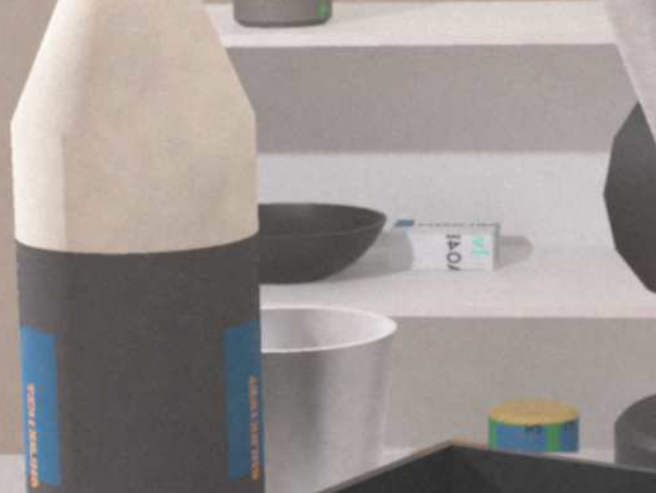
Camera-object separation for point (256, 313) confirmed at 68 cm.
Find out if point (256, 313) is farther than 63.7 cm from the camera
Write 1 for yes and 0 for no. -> 1
